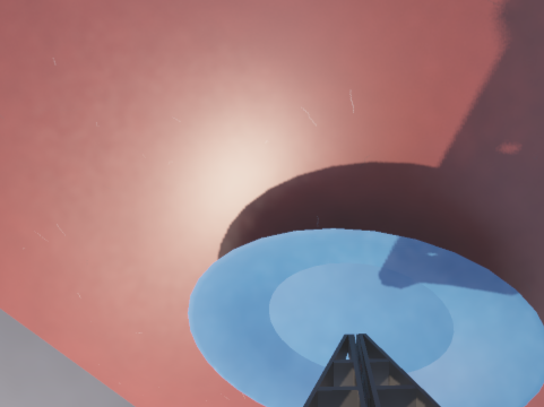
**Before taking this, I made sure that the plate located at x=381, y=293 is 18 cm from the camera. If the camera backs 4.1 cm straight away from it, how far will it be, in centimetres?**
22.1 cm

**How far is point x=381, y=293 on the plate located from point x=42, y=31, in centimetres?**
Roughly 17.6 cm

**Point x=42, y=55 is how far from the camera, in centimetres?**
Roughly 15.1 cm

